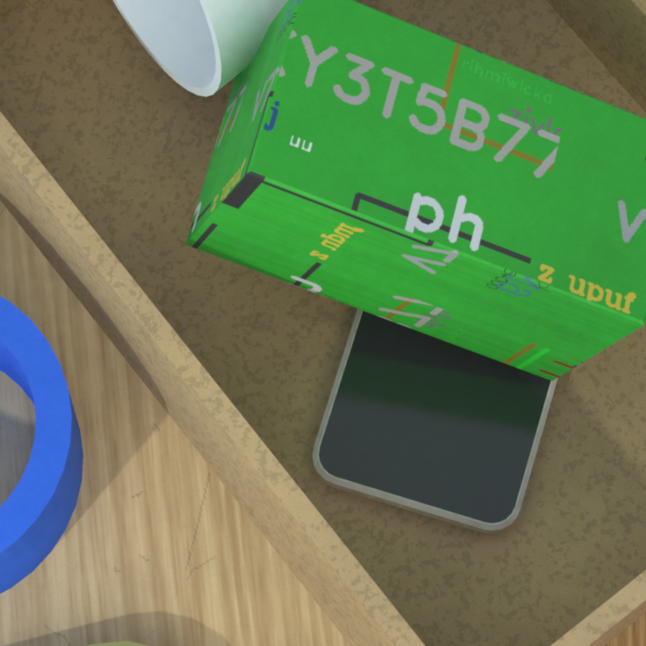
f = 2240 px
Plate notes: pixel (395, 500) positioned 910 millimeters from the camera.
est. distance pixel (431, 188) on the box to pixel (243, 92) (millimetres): 95
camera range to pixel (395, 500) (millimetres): 910
